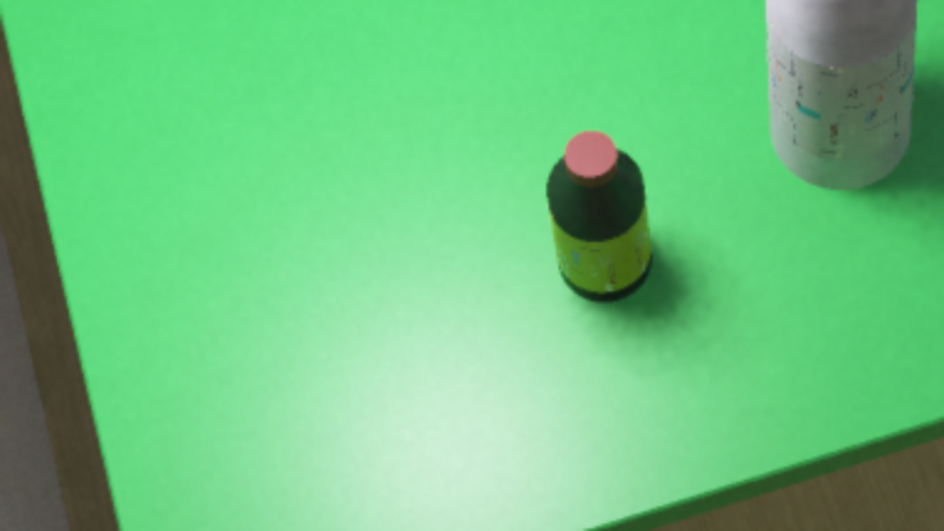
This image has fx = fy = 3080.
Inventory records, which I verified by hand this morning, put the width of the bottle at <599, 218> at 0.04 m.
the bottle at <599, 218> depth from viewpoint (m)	1.31
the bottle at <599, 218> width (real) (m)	0.04
